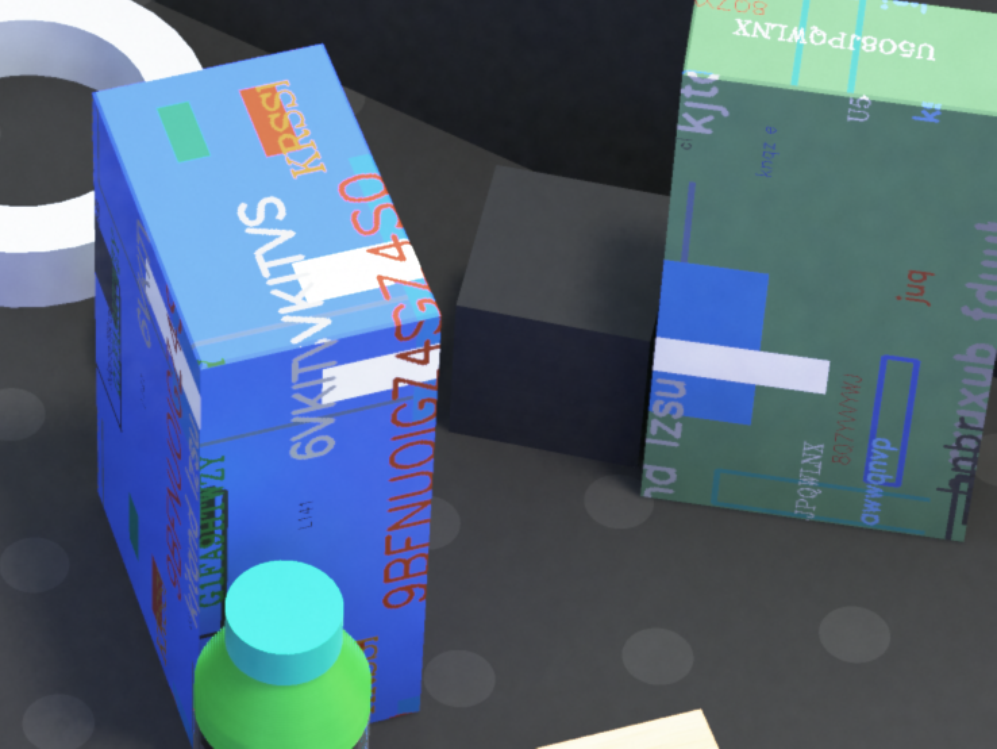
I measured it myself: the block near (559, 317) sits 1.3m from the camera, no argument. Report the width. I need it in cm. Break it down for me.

Distance from the camera = 130.0 cm (your figure)
Edge pixels: (458, 296), (656, 332)
Span in the image = sqrt((656 - 458)^2 + (332 - 296)^2) = 201 px
Focal length ≈ 5410 px
True span = distance from the camera * span in the image / focal length = 130.0 * 201 / 5410 = 4.8 cm
